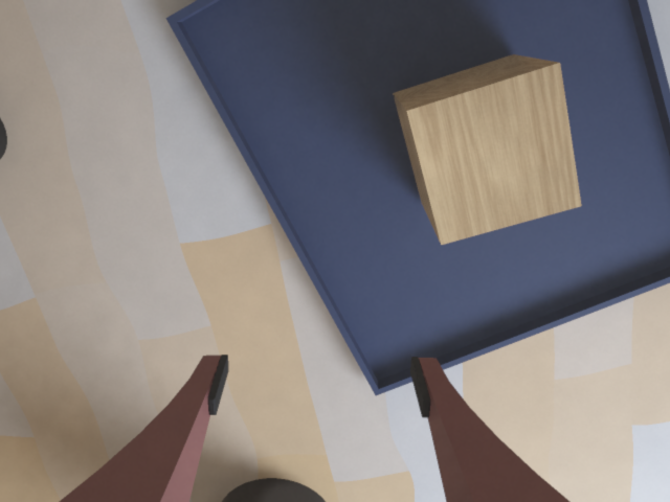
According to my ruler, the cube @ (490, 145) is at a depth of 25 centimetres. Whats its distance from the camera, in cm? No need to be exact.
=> 25 centimetres
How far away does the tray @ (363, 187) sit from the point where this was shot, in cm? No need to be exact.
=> roughly 33 centimetres
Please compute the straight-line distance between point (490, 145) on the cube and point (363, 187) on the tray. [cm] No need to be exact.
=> roughly 9 centimetres
